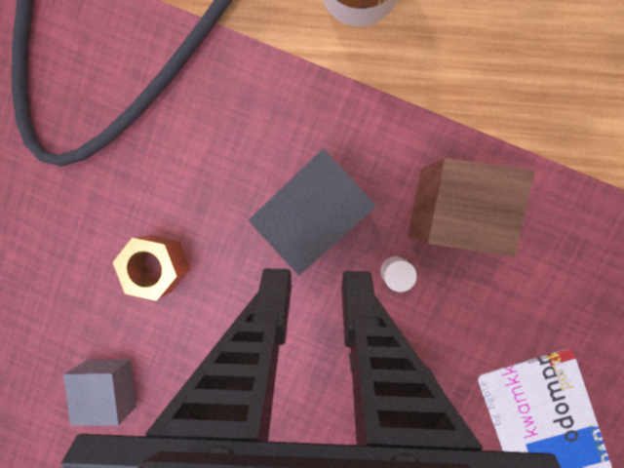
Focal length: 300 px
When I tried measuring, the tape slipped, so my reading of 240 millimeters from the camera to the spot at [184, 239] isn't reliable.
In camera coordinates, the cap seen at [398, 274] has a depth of 159 millimeters.
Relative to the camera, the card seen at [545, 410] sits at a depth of 174 millimeters.
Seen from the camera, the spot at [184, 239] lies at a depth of 181 millimeters.
